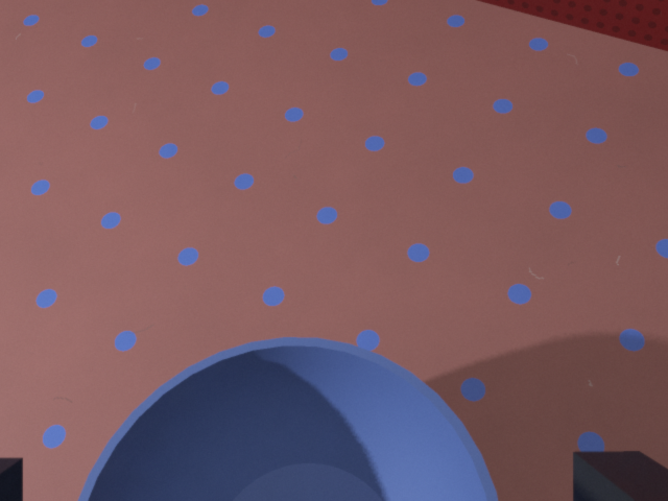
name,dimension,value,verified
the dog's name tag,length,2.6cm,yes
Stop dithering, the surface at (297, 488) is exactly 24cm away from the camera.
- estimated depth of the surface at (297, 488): 24cm.
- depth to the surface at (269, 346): 22cm.
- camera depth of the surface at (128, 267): 30cm.
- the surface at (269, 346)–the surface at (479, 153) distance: 14cm.
